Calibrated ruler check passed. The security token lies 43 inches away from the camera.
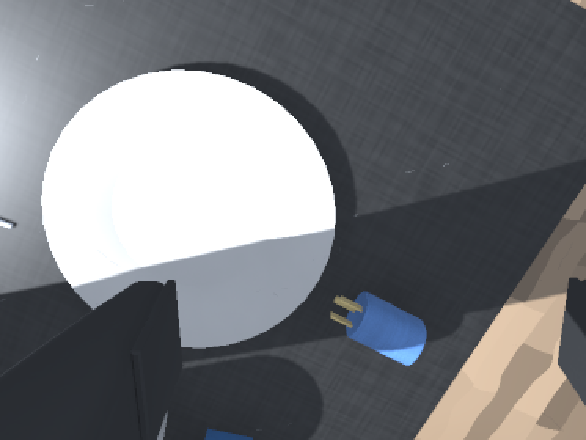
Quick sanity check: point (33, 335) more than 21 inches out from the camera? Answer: No.
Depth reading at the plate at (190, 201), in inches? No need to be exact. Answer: I'd estimate 16 inches.
